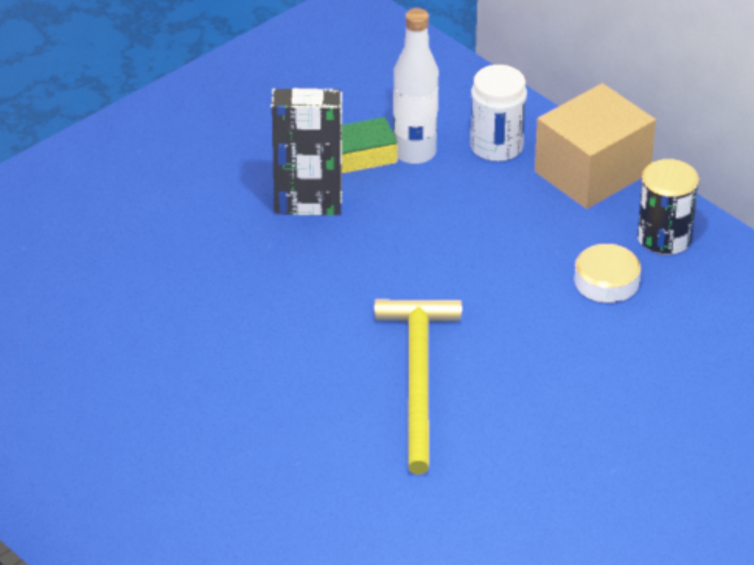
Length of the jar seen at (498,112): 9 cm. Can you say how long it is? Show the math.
Physical size = 9.0 cm, as given
There's nothing to calculate: the length is 9.0 cm.
